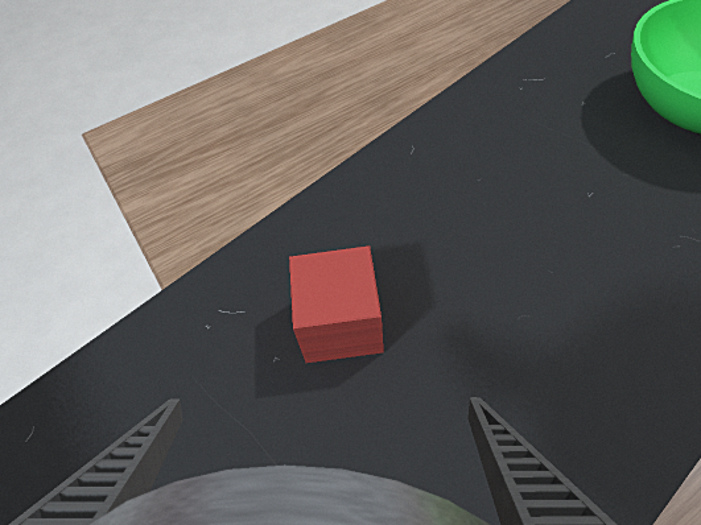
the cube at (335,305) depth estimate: 209 mm
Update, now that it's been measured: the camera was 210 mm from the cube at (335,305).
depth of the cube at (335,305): 210 mm
